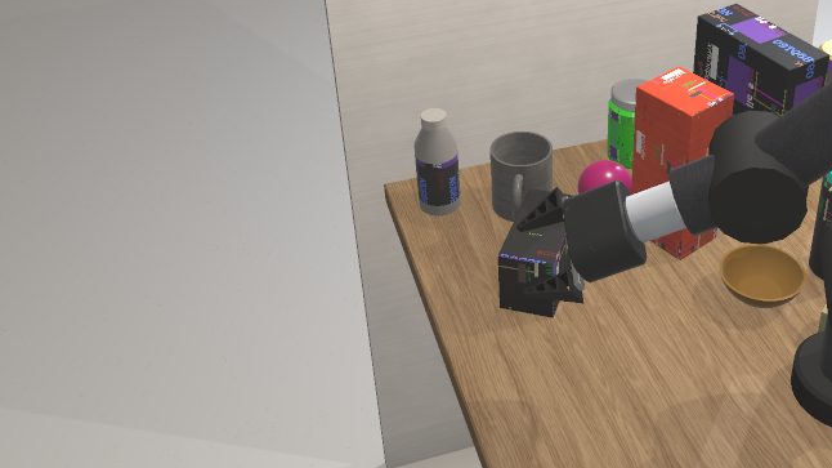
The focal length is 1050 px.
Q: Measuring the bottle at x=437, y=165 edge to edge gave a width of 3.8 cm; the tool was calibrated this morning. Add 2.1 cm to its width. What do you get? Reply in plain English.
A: That comes to 5.9 cm.
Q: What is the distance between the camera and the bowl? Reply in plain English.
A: In camera coordinates, the bowl has a depth of 91.1 cm.
